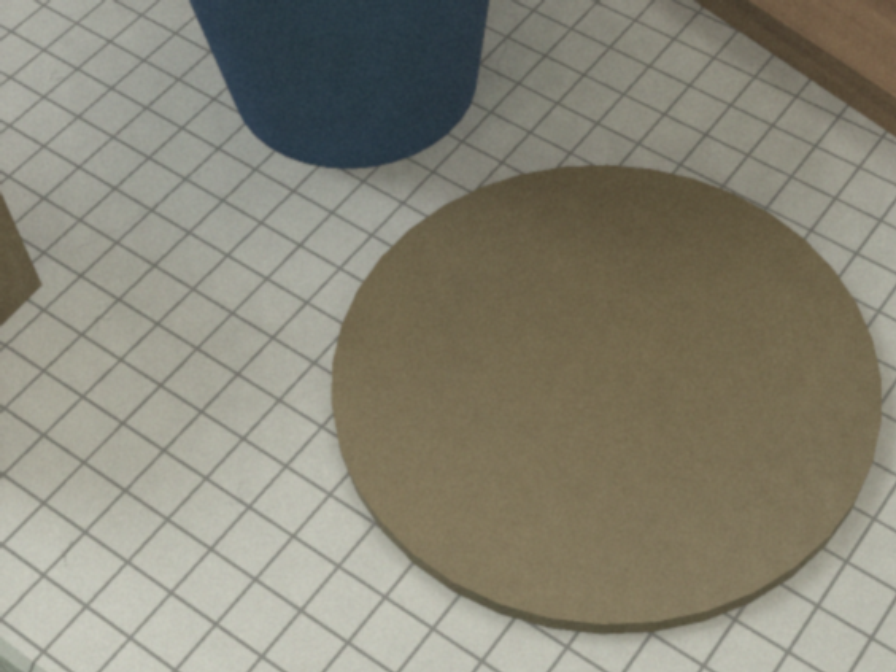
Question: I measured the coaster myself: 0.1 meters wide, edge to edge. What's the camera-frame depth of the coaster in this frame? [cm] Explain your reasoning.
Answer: Real size = 10.0 cm (from the question)
Edges: (331, 399), (880, 399)
Size in the image = 880 − 331 = 549 px
Focal length ≈ 1500 px
Distance from the camera = focal length × real size ÷ size in the image = 1500 × 10.0 ÷ 549 = 27.3 cm
